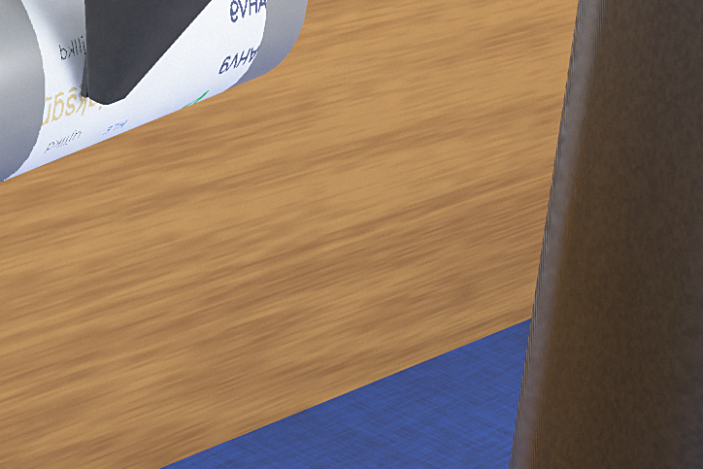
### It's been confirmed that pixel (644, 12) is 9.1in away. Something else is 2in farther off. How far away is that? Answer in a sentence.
That comes to 11.1in.

